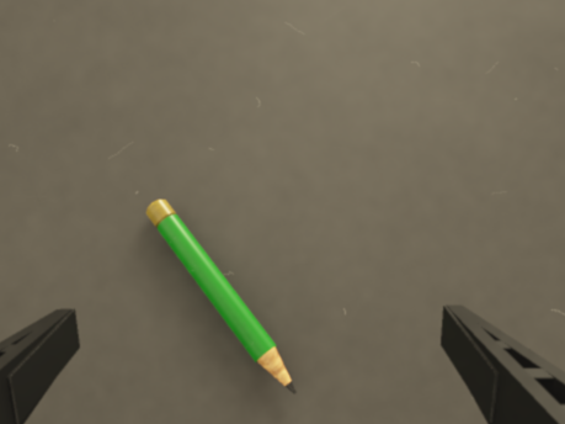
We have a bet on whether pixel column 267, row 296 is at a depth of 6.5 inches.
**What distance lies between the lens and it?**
7.9 inches

